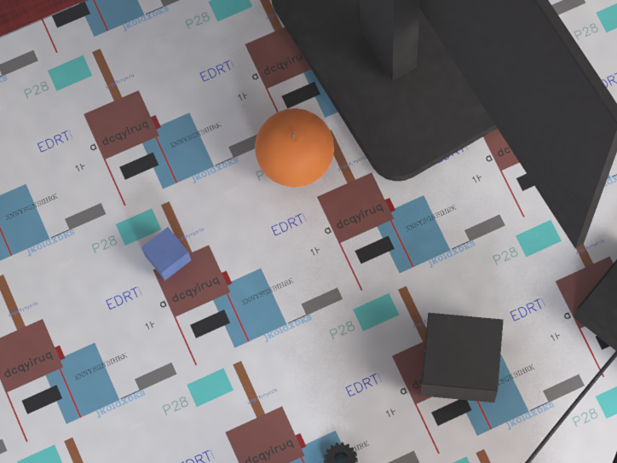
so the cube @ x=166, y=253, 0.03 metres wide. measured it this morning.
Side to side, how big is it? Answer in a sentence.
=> The cube @ x=166, y=253 measures 0.03 metres across.
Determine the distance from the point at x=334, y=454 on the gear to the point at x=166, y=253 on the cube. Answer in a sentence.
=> A string stretched from the point at x=334, y=454 on the gear to the point at x=166, y=253 on the cube would measure 0.22 metres.
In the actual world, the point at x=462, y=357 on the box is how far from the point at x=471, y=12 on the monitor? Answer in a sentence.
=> Measured point to point, the point at x=462, y=357 on the box and the point at x=471, y=12 on the monitor are 0.32 metres apart.
